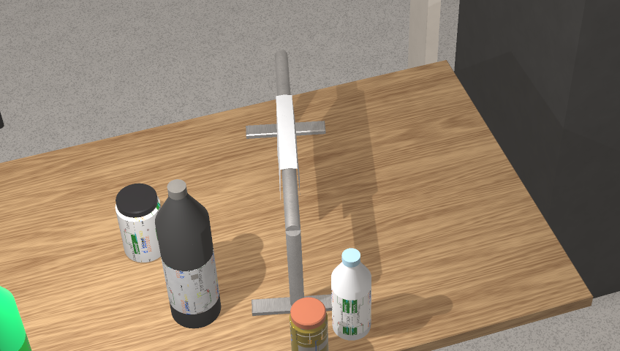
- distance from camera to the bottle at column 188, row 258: 1.91 meters.
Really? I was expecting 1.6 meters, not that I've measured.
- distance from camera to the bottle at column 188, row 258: 1.91 meters.
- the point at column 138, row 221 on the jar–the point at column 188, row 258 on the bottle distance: 0.19 meters.
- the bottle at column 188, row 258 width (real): 0.09 meters.
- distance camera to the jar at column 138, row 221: 2.06 meters.
